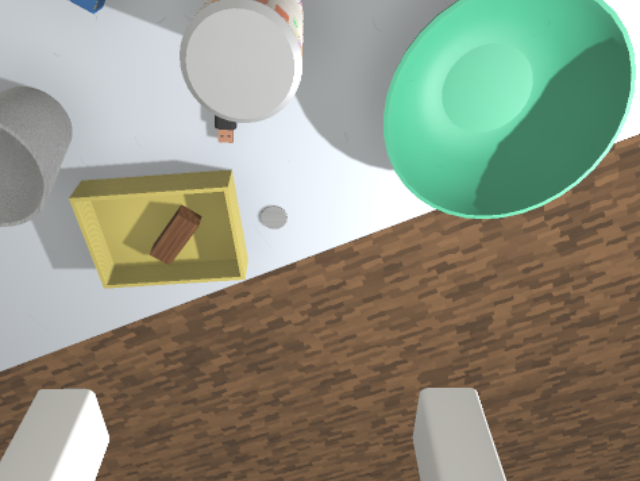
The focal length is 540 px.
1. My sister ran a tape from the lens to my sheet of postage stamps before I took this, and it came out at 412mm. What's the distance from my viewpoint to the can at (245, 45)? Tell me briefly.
The can at (245, 45) sits 288mm from the camera.
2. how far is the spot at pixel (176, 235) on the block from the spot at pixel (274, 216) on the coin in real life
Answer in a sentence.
Between the spot at pixel (274, 216) on the coin and the spot at pixel (176, 235) on the block, the distance is 88mm.
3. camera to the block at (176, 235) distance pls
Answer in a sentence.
Relative to the camera, the block at (176, 235) sits at a depth of 476mm.
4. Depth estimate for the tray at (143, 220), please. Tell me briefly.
The scene depth at the tray at (143, 220) is 486mm.
